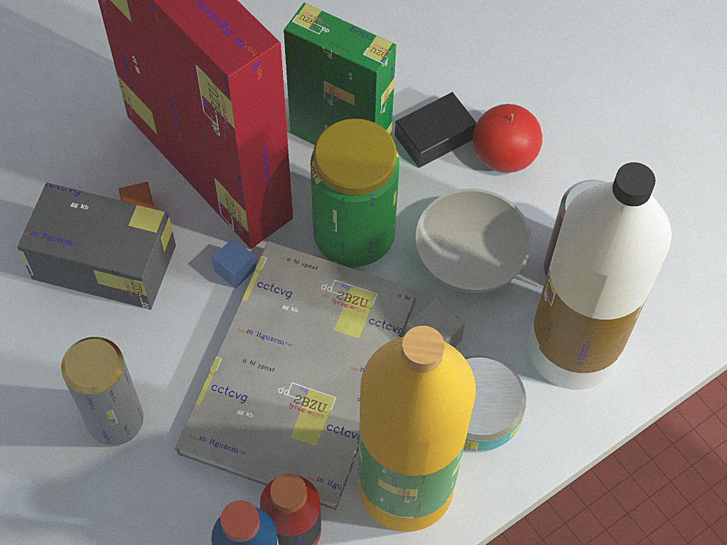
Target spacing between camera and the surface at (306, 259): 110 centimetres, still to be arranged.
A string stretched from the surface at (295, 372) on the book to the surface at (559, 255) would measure 29 centimetres.
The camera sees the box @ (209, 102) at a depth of 115 centimetres.
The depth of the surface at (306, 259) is 131 centimetres.
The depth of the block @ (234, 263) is 129 centimetres.
